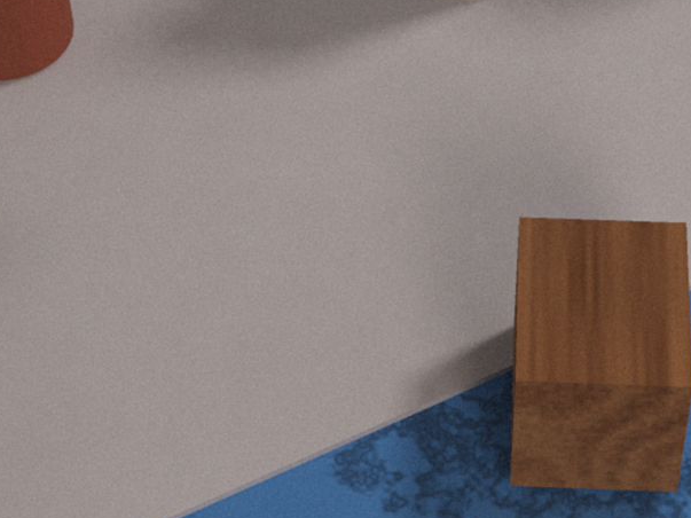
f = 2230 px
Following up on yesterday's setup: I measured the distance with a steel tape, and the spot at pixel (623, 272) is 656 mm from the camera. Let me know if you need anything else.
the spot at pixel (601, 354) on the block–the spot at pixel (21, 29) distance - 250 mm
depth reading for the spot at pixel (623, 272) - 656 mm
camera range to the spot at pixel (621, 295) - 651 mm
